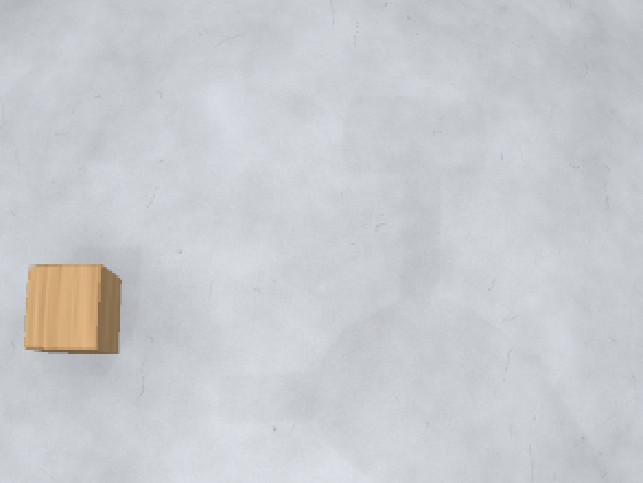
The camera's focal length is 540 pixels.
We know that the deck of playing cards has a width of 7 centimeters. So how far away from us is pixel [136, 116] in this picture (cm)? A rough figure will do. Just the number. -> 23
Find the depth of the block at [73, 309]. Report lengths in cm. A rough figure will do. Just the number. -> 18
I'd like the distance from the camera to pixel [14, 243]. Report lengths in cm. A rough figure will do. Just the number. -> 21
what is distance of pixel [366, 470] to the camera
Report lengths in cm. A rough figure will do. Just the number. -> 20
